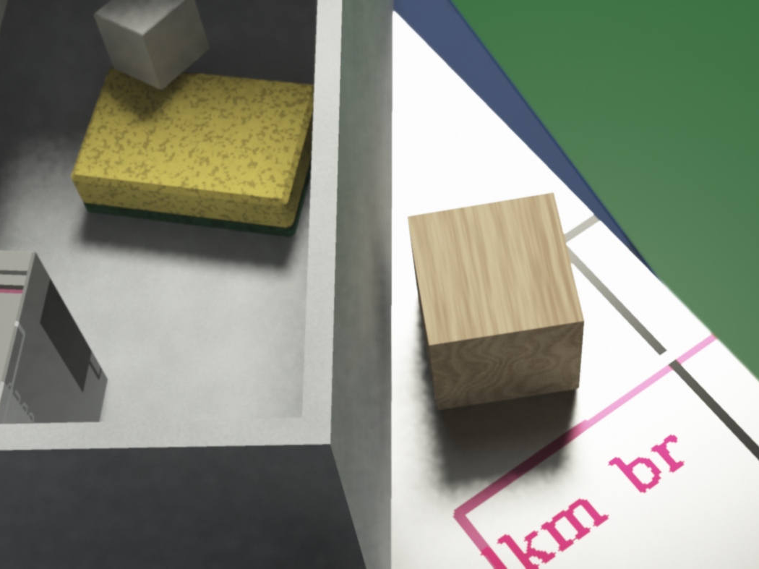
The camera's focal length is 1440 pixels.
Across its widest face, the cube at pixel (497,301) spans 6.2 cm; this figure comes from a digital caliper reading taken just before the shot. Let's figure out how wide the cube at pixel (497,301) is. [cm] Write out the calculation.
Actual size ≈ 6.2 cm (from the question)
There's nothing to calculate: the width is 6.2 cm.
